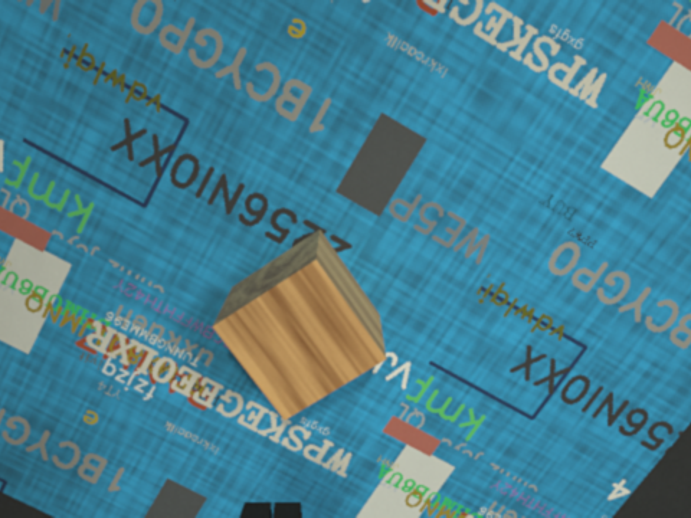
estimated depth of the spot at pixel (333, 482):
12 inches.
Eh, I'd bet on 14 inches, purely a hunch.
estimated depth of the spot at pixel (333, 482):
12 inches.
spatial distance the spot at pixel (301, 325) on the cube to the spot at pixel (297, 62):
4 inches.
